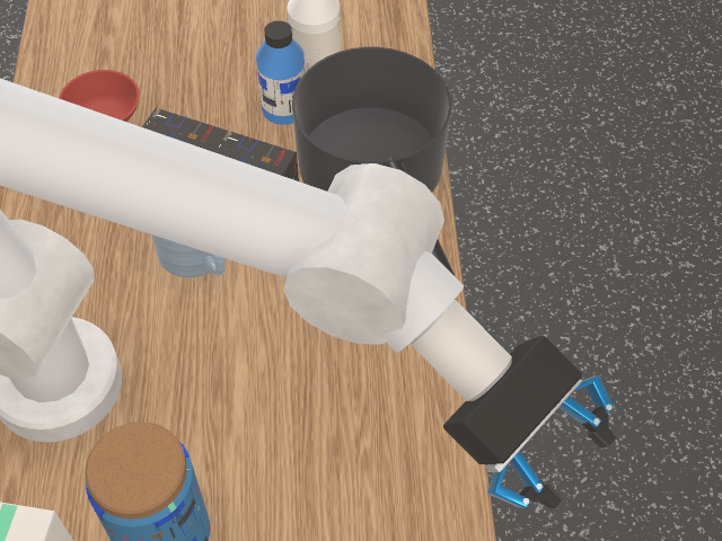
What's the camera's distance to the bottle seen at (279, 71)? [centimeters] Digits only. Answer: 115
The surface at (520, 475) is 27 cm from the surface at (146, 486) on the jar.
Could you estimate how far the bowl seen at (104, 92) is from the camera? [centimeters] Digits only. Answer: 117
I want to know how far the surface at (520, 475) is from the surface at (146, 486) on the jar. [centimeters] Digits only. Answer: 27
